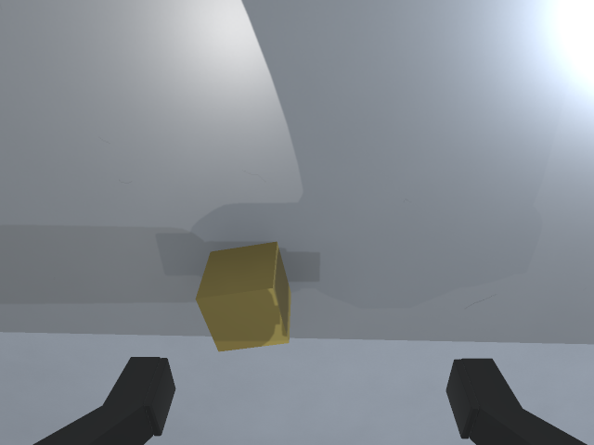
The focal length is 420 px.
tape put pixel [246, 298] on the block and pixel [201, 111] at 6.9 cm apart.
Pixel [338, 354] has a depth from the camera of 21.6 cm.
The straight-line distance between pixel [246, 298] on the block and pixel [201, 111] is 6.9 cm.
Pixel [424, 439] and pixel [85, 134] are 24.9 cm apart.
